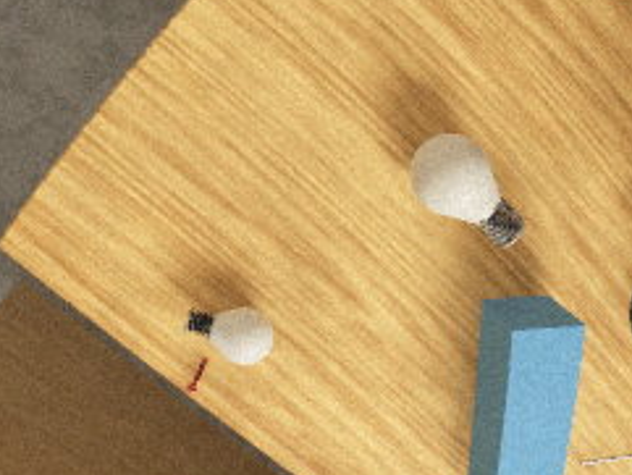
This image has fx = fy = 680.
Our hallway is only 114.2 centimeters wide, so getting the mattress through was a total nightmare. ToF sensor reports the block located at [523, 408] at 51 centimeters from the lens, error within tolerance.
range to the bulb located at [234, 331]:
50.4 centimeters
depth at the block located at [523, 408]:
51 centimeters
